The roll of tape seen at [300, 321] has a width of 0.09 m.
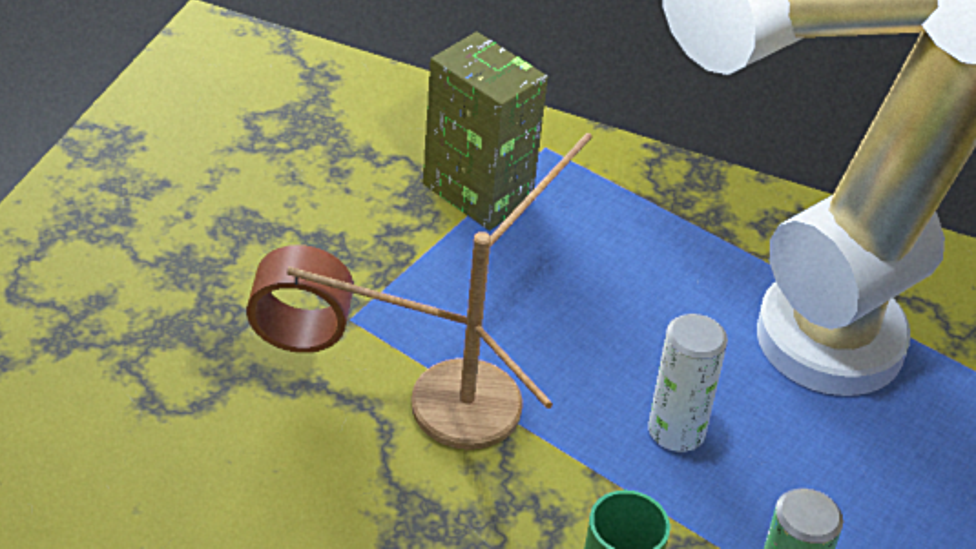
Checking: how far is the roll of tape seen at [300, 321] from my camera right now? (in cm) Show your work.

Real span = 9.0 cm, as given
Opposite edges: (252, 289), (348, 308)
Apparent span = √((348 − 252)² + (308 − 289)²) = 98 px
Focal length ≈ 1720 px
Depth = focal length × real span / apparent span = 1720 × 9.0 / 98 = 158.0 cm
